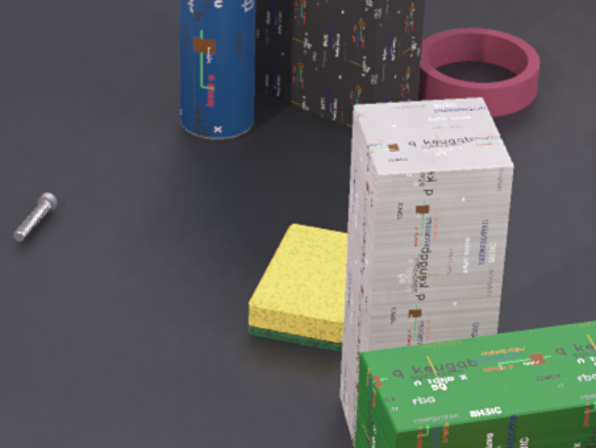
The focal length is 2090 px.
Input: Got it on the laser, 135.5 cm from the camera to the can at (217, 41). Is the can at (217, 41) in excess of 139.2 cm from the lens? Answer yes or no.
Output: no
